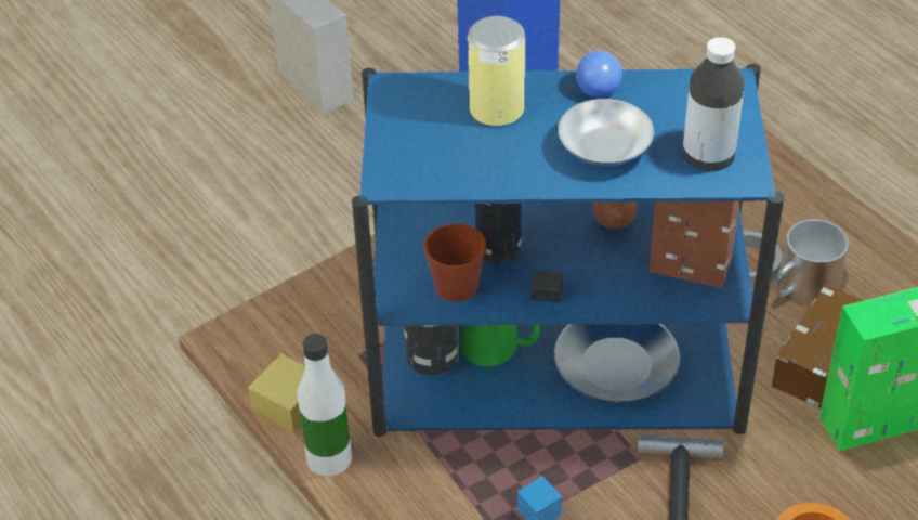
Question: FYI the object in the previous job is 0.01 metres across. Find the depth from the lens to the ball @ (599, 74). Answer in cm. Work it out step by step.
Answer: Physical size: about 5.5 cm
Edge pixels: (576, 74), (621, 74)
Apparent size = 621 - 576 = 45 px
Focal length: about 1680 px
Distance from the camera = focal length * physical size / apparent size = 1680 * 5.5 / 45 = 205.3 cm
